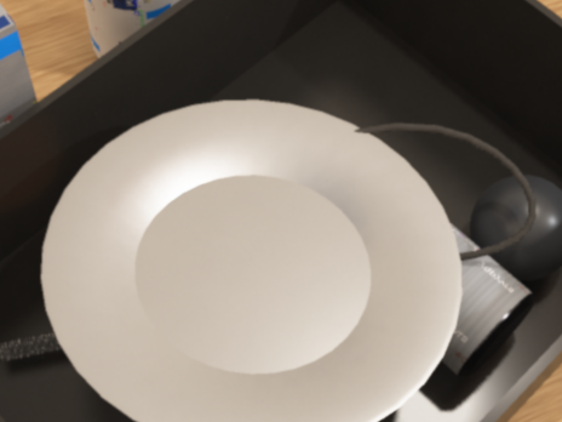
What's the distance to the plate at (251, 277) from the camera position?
Its depth is about 587 millimeters.

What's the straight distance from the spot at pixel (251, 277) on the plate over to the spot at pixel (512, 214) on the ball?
Around 170 millimeters.

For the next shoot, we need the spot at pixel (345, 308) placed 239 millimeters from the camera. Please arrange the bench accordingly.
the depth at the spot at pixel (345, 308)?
Its depth is about 579 millimeters.

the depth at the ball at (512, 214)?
Looks like 643 millimeters.

